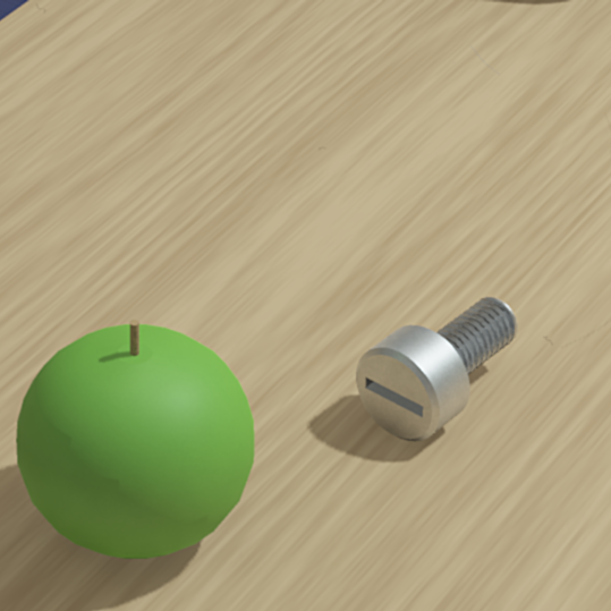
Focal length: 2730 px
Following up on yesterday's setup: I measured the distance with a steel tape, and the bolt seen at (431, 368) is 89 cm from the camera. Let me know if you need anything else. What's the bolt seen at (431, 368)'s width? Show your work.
Depth = 89.0 cm, as given
Endpoints: (411, 325), (468, 398)
Size in pixels = sqrt((468 - 411)^2 + (398 - 325)^2) = 93 px
Actual size = depth * size in pixels / focal length = 89.0 * 93 / 2730 = 3.0 cm
